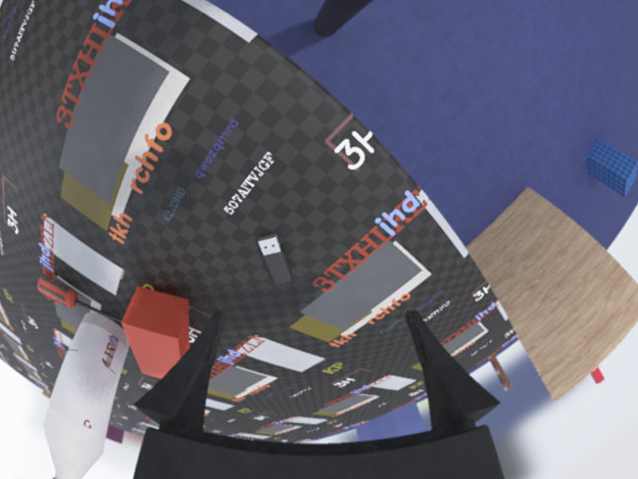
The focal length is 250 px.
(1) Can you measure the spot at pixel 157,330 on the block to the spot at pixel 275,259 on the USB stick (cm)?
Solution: Around 10.9 centimetres.
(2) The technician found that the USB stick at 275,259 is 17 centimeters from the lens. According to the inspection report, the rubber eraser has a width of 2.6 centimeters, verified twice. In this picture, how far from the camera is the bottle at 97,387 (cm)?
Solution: Around 14.3 centimetres.
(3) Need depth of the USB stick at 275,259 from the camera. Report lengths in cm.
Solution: 17 centimetres.
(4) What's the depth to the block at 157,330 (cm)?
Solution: Around 15.7 centimetres.
